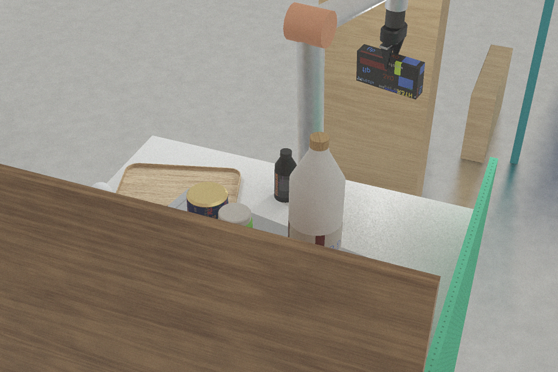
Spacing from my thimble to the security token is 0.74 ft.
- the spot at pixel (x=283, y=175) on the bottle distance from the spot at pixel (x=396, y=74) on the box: 1.3 ft.
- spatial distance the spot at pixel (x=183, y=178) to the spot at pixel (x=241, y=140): 5.5 ft.
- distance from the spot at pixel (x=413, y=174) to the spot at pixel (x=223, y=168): 4.1 ft.
